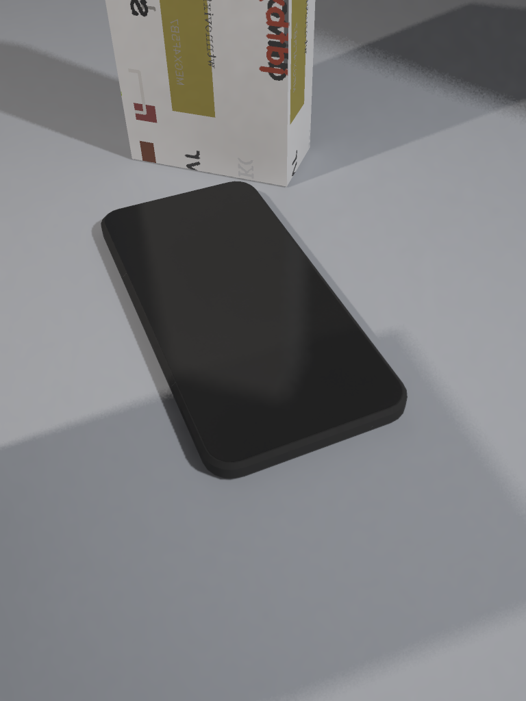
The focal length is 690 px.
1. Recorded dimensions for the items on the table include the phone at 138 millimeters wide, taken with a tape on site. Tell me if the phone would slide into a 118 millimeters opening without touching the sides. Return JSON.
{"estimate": false}
